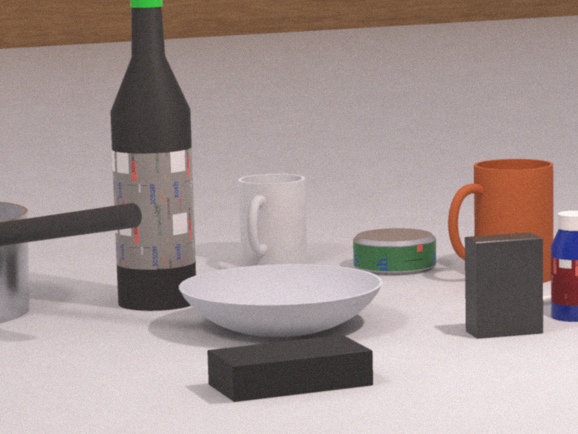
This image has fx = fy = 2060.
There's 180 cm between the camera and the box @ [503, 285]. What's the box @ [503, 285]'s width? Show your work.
Distance ≈ 180.0 cm (given)
Opposite edges: (465, 285), (542, 285)
Apparent size = 542 − 465 = 77 px
Physical size = distance × apparent size ÷ focal length = 180.0 × 77 ÷ 2060 = 6.7 cm
